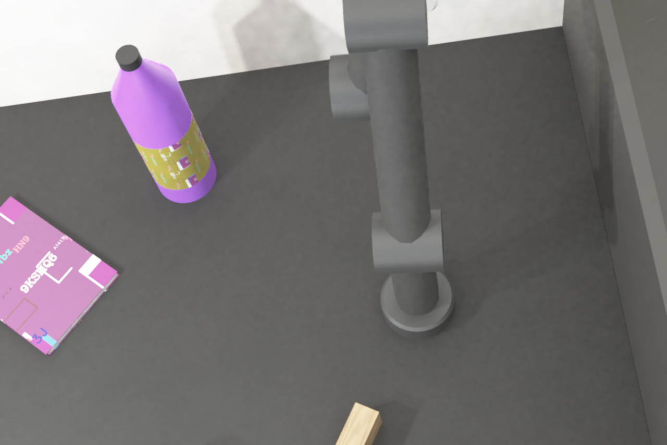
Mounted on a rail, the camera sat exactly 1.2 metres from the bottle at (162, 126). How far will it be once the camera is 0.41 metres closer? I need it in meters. 0.79
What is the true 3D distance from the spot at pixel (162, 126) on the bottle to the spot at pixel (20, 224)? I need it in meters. 0.26
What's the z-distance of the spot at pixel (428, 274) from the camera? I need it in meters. 1.14
